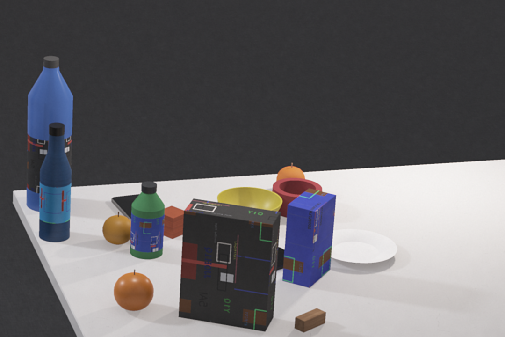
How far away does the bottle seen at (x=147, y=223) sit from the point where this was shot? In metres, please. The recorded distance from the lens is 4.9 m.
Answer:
The distance from the camera to the bottle seen at (x=147, y=223) is 4.9 m.
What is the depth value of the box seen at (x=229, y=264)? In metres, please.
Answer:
Relative to the camera, the box seen at (x=229, y=264) sits at a depth of 4.56 m.
